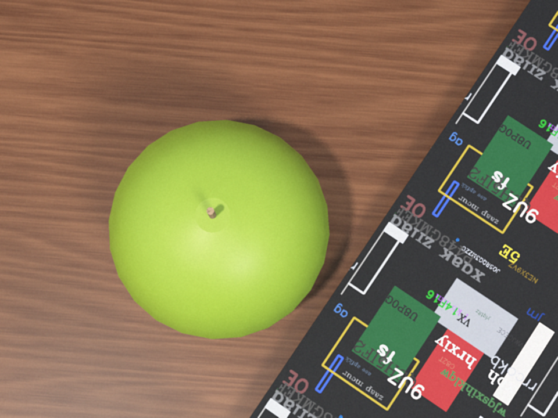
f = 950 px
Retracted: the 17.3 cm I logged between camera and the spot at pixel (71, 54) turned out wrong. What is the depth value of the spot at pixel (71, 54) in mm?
407
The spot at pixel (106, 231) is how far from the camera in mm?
396
